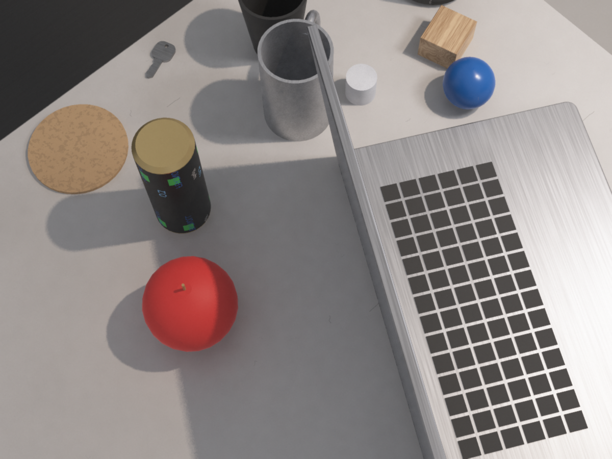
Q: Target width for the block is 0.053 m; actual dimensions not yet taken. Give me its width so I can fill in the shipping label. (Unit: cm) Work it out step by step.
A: Distance ≈ 94.9 cm
Opposite edges: (426, 28), (467, 47)
Size in the image = sqrt((467 - 426)^2 + (47 - 28)^2) = 45 px
Focal length ≈ 950 px
Physical size = distance * size in the image / focal length = 94.9 * 45 / 950 = 4.5 cm
